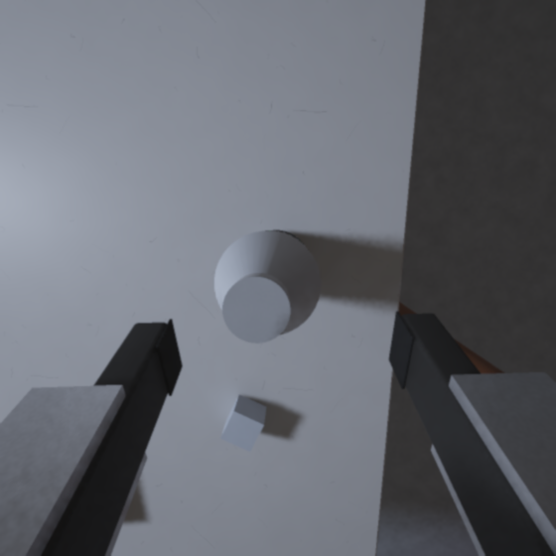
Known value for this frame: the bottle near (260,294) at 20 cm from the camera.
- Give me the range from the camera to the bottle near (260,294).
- In camera coordinates, the bottle near (260,294) has a depth of 20 cm.
